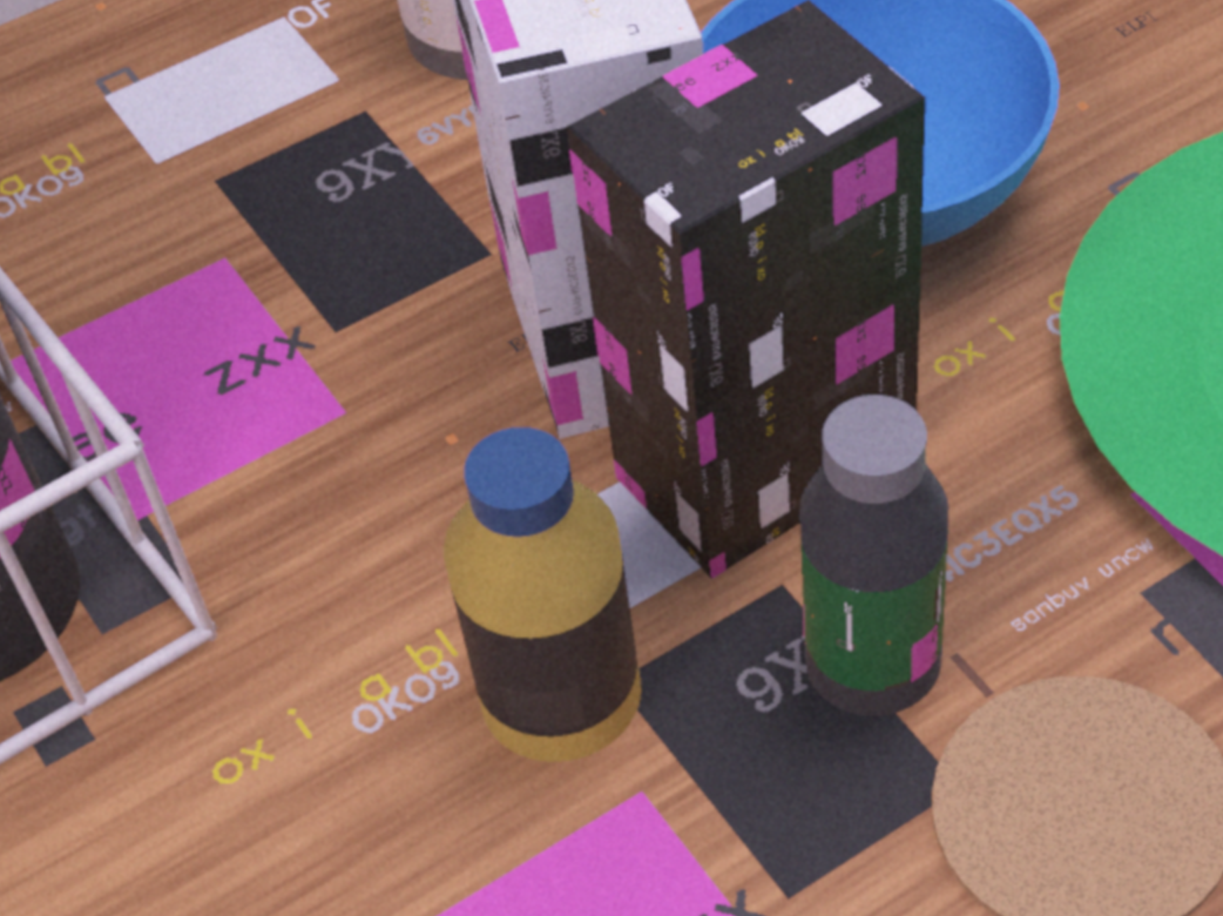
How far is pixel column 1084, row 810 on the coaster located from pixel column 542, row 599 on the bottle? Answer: about 183mm
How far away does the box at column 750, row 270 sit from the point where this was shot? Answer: about 672mm
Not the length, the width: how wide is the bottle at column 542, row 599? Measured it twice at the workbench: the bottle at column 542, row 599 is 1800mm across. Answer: That 1800mm doesn't fit this picture. I'd estimate 51mm.
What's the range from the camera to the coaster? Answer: about 713mm
